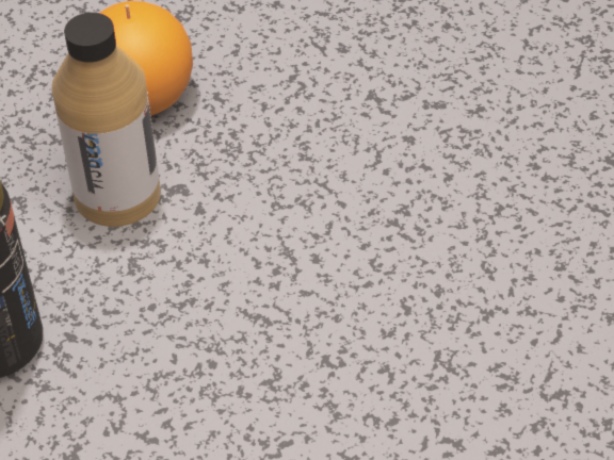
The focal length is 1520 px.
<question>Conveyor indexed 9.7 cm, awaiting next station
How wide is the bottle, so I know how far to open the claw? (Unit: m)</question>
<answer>0.057</answer>
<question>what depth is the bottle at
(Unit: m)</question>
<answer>0.931</answer>
